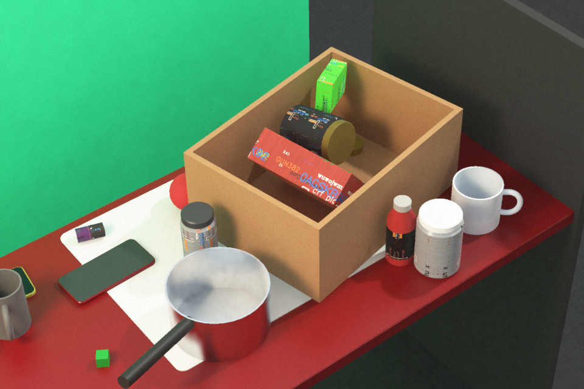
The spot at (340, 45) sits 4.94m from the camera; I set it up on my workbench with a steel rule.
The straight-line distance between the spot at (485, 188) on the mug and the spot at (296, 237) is 0.53m.
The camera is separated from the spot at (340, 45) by 4.94m.
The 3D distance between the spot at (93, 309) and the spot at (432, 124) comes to 0.9m.
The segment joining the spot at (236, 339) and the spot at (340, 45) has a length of 2.59m.
